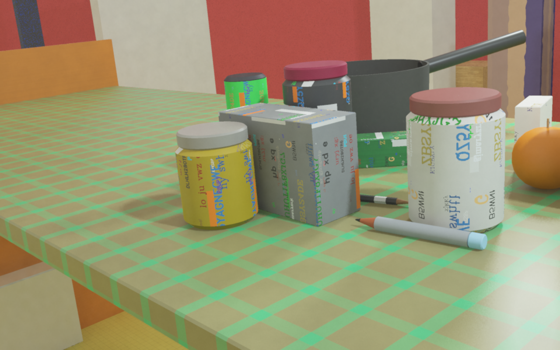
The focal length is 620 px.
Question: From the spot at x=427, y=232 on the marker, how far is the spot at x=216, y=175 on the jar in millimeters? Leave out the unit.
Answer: 209

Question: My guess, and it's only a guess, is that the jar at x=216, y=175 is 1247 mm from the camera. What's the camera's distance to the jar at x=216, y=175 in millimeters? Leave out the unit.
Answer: 615

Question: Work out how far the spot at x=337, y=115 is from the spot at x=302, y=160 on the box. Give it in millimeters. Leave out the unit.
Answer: 58

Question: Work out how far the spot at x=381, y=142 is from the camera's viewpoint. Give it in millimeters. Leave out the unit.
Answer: 804

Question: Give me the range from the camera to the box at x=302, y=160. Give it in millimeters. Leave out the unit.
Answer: 613

